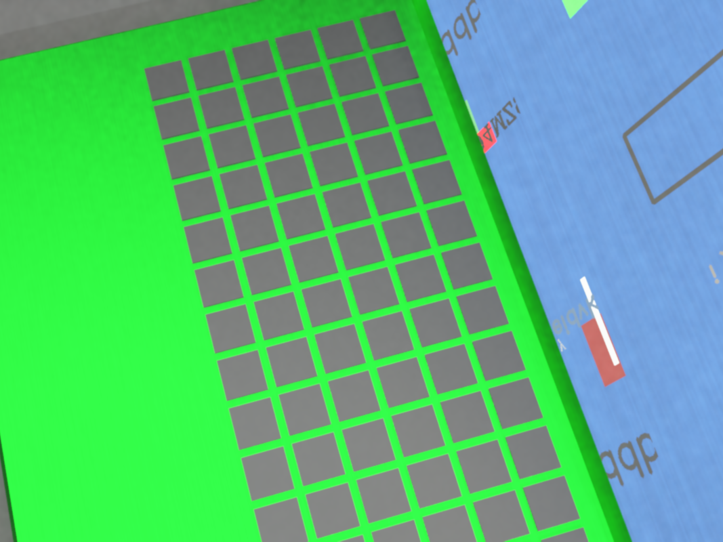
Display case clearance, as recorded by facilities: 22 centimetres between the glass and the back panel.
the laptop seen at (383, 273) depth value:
38 centimetres.
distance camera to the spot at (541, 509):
35 centimetres.
